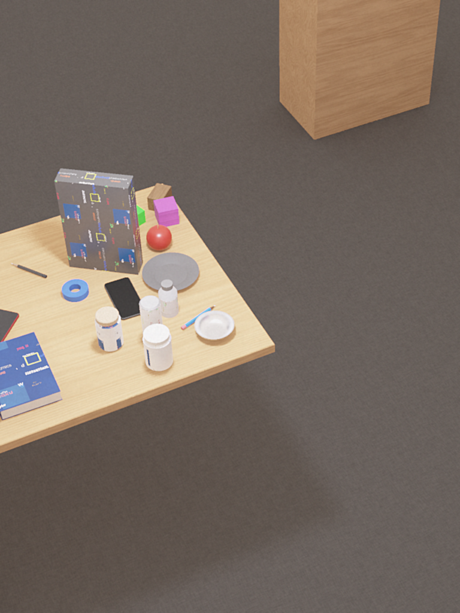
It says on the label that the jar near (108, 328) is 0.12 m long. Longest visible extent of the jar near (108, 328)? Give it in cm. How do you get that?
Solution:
Actual size ≈ 12.0 cm (as stated)
So the length is 12.0 cm.
